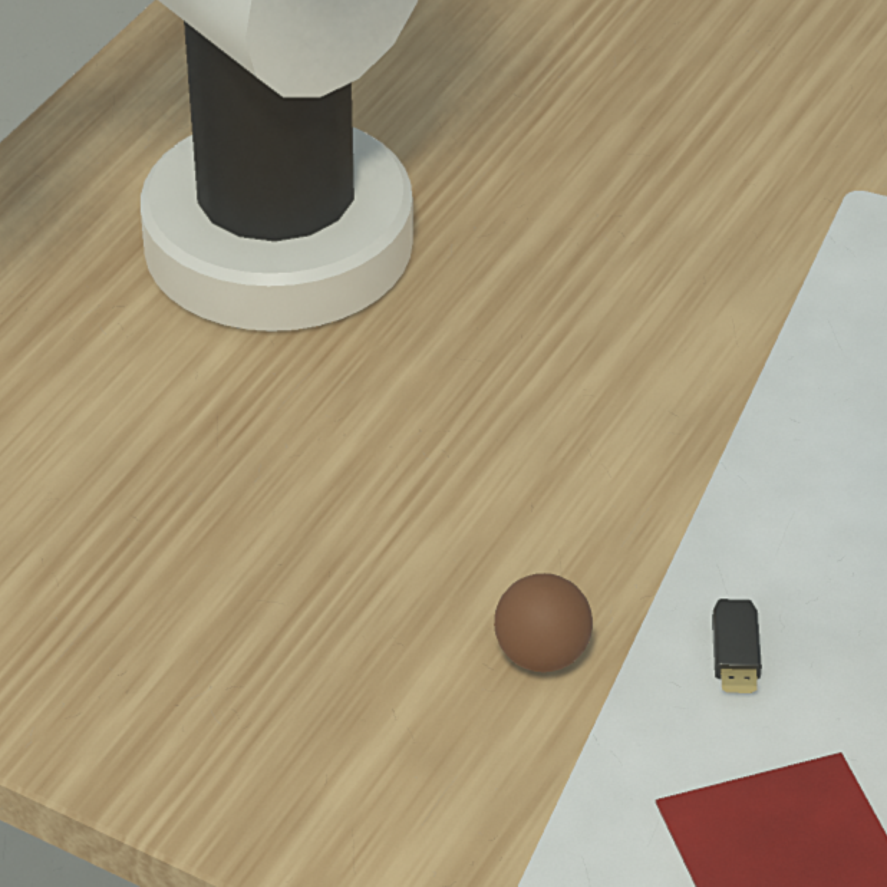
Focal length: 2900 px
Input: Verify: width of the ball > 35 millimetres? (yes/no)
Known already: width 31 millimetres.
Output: no
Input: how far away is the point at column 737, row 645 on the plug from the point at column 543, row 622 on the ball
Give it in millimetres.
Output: 66 millimetres
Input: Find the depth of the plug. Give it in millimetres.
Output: 933 millimetres
